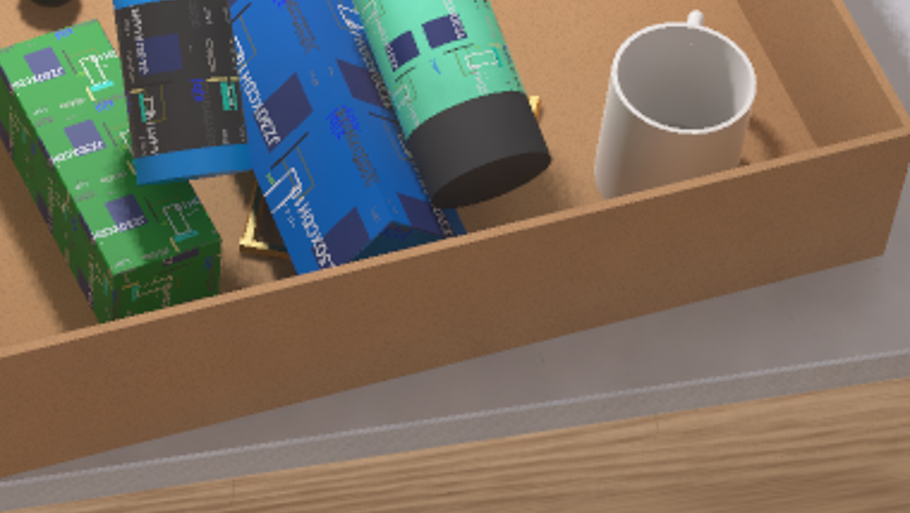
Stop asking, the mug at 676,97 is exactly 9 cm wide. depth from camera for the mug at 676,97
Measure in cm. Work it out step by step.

Physical size ≈ 9.0 cm (given)
Opposite edges: (606, 97), (747, 122)
Apparent size = √((747 - 606)² + (122 - 97)²) = 143 px
Focal length ≈ 3950 px
Distance = focal length · physical size / apparent size = 3950 · 9.0 / 143 = 248.6 cm
